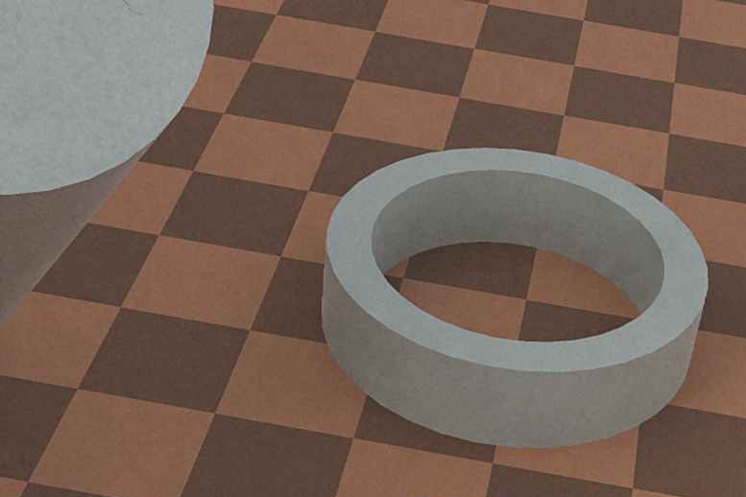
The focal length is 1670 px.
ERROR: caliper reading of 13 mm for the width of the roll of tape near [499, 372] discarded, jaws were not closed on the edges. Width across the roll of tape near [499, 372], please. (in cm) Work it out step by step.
Distance ≈ 41.4 cm
Opposite edges: (325, 271), (698, 324)
Apparent size = sqrt((698 - 325)^2 + (324 - 271)^2) = 377 px
Physical size = distance * apparent size / focal length = 41.4 * 377 / 1670 = 9.3 cm
